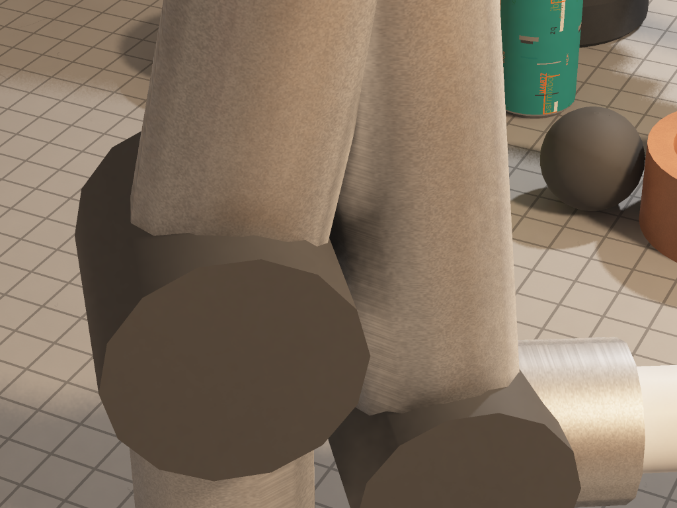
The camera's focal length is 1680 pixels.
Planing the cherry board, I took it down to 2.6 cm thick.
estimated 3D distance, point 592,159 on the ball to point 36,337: 30.4 cm
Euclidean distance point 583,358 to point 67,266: 35.7 cm
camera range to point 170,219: 49.6 cm
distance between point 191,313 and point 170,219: 3 cm
